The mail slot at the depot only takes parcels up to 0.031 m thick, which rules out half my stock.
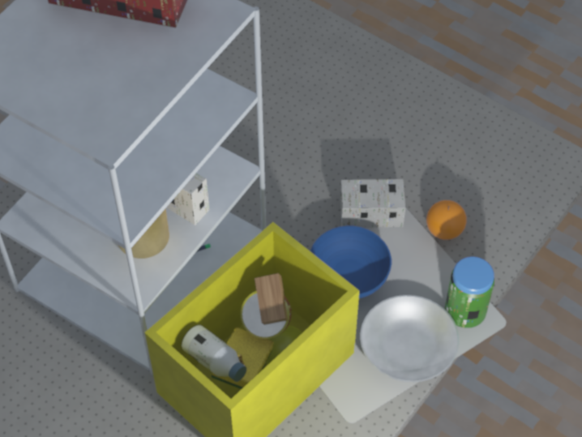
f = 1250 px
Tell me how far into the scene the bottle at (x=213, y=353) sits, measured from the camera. 2.06 m
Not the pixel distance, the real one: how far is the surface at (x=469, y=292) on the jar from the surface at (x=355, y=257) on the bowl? 0.27 m
